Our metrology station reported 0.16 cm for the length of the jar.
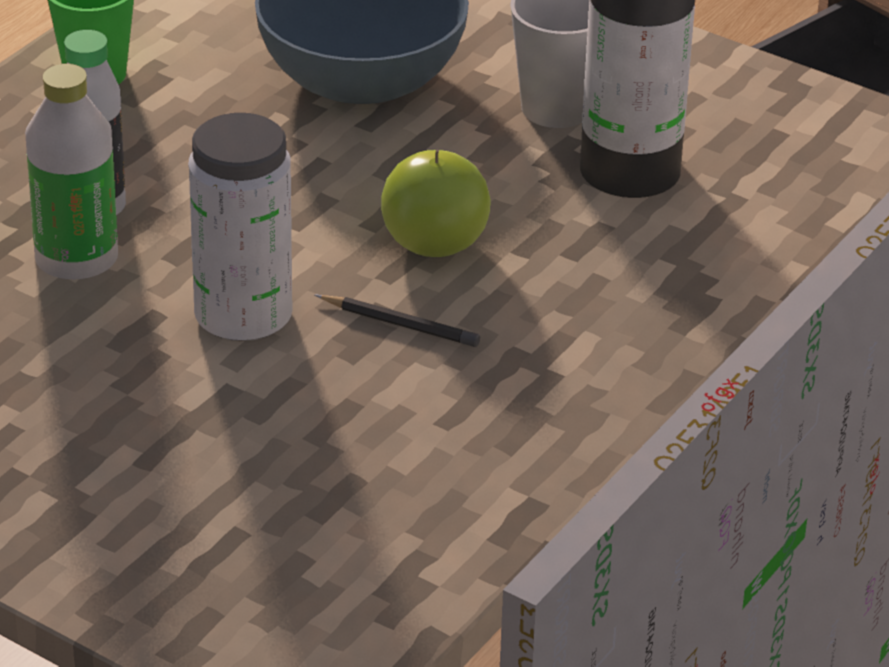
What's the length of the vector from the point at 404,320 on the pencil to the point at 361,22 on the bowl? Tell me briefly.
0.38 meters or so.
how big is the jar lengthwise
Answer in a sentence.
That 0.16 cm doesn't fit this picture. I'd estimate 0.16 meters.
